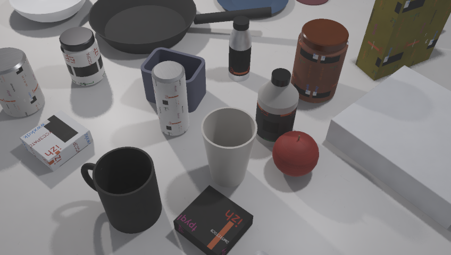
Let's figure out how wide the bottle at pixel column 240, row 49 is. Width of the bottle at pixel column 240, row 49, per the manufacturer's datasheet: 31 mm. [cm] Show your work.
Physical span = 3.1 cm (your figure)
No estimate is needed, so the answer is 3.1 cm.
